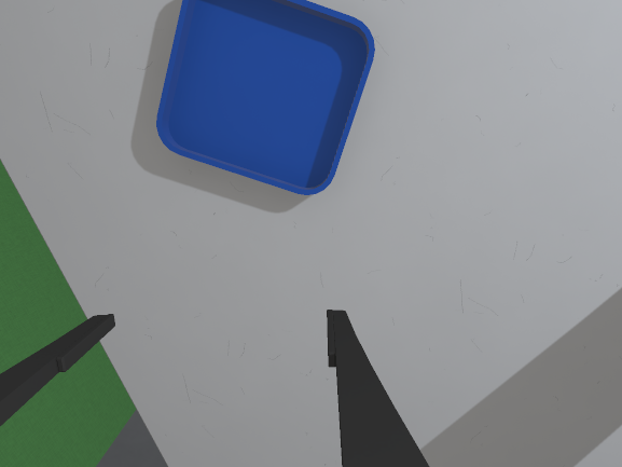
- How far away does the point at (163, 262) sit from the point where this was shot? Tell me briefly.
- 25.6 cm from the camera.
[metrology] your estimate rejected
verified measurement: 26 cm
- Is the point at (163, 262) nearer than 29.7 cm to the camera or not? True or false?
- true
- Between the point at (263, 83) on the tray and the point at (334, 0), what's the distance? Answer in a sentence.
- I get 5.8 cm.
